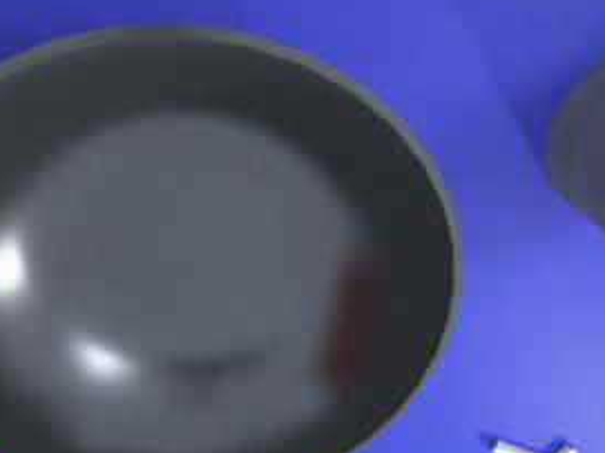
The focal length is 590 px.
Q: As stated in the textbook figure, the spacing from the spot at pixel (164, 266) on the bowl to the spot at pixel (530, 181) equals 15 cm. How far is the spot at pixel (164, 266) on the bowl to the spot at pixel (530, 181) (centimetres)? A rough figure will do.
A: 15
